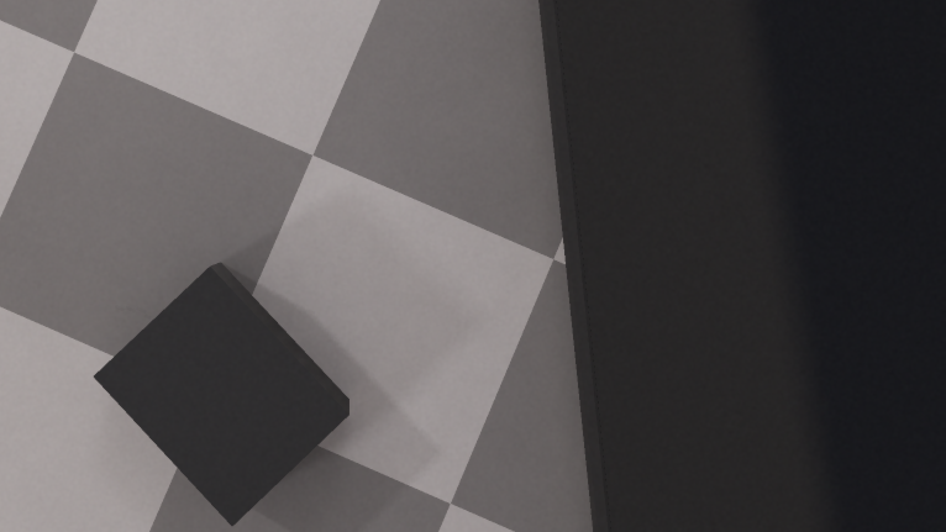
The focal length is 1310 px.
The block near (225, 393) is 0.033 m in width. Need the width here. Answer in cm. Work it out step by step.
Actual size ≈ 3.3 cm (from the question)
So the width is 3.3 cm.
